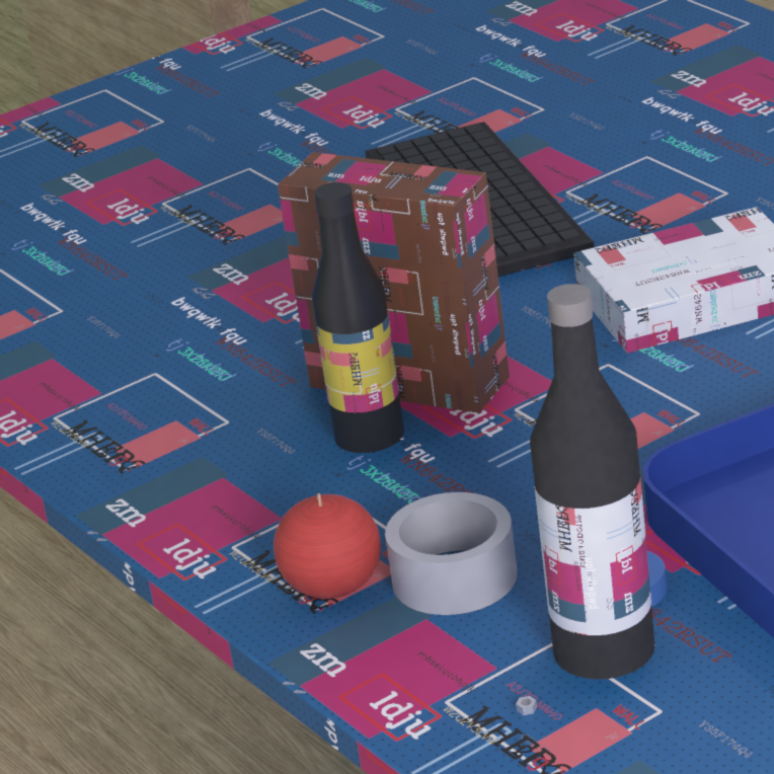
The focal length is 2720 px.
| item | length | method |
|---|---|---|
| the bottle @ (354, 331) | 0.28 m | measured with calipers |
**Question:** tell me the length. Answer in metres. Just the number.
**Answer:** 0.28

